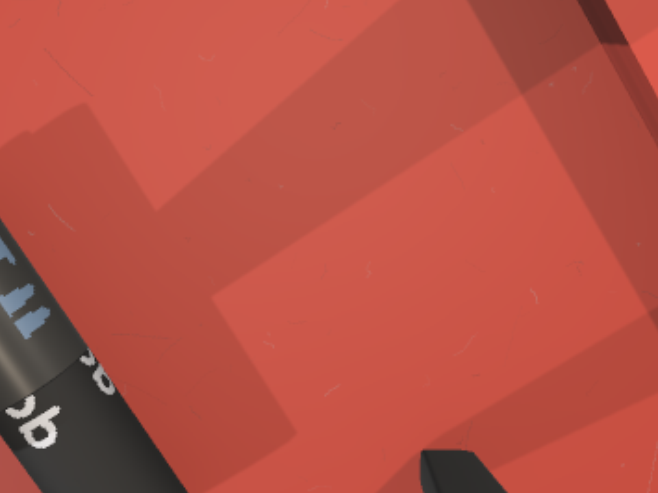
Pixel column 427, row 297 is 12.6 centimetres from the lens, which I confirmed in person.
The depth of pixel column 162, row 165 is 12.1 centimetres.
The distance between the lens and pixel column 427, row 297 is 12.6 centimetres.
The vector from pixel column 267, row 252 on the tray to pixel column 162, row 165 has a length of 2.1 centimetres.
